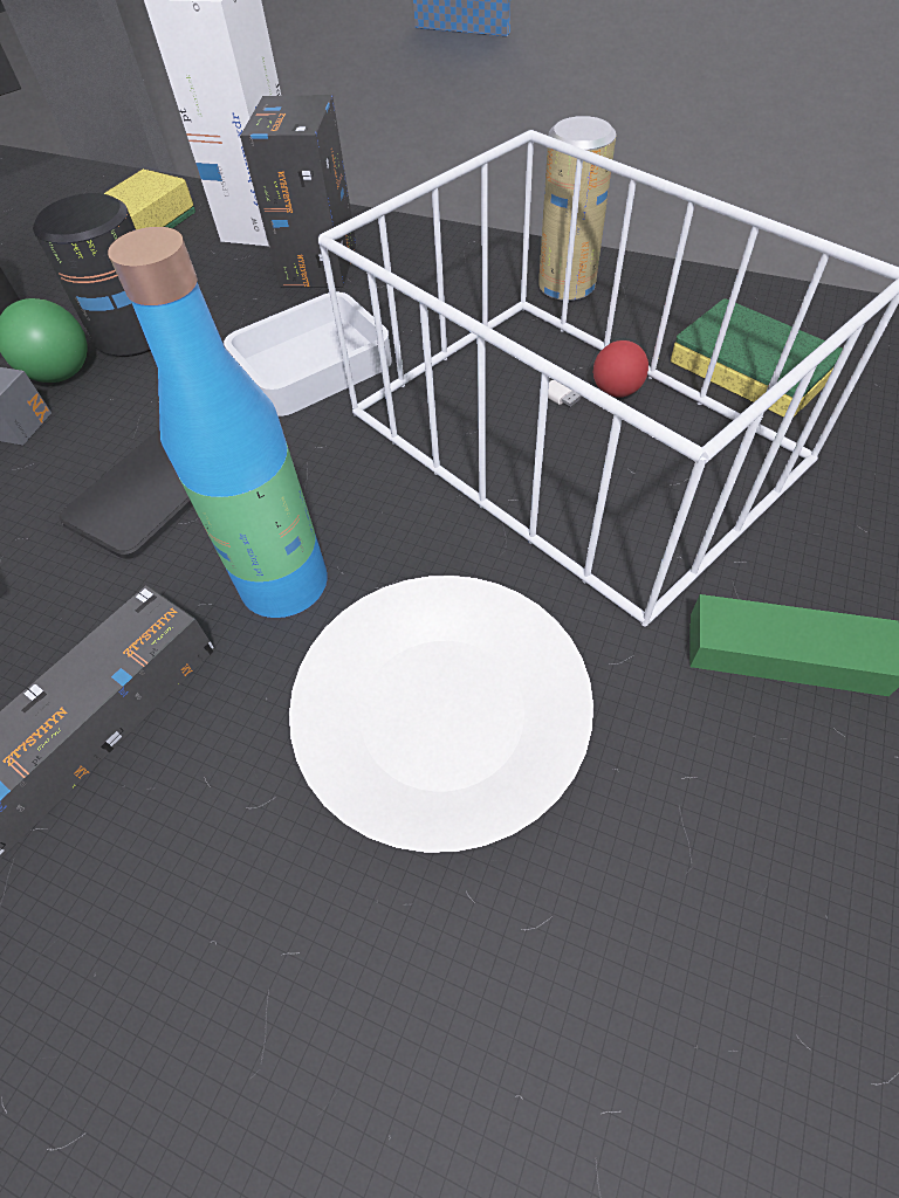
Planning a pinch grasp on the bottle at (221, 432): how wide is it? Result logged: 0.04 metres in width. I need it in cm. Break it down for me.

Actual size: about 4.0 cm (your figure)
So the width is 4.0 cm.
